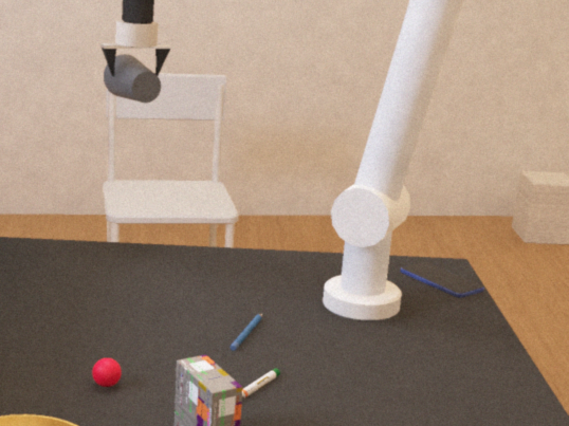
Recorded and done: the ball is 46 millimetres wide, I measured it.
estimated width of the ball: 46 millimetres
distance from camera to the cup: 2130 millimetres
